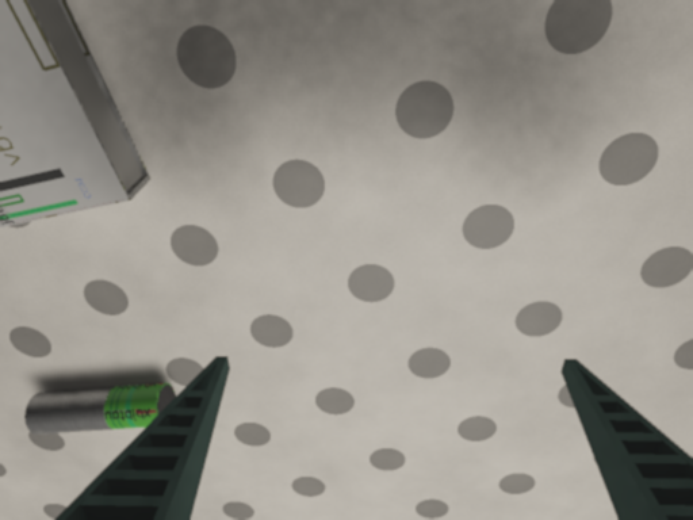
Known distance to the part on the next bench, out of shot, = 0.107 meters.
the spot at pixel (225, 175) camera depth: 0.192 meters
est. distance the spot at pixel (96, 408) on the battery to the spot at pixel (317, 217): 0.148 meters
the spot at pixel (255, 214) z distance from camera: 0.201 meters
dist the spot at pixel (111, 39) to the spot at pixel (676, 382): 0.28 meters
